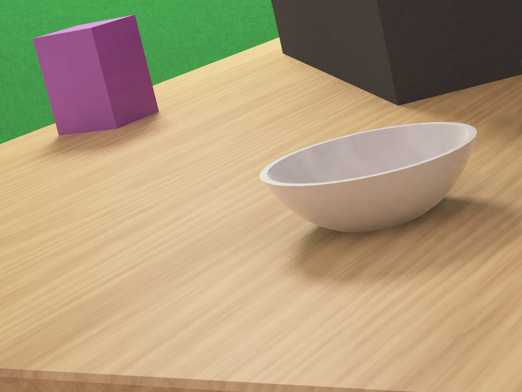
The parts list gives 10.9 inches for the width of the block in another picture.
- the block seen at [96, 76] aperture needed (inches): 3
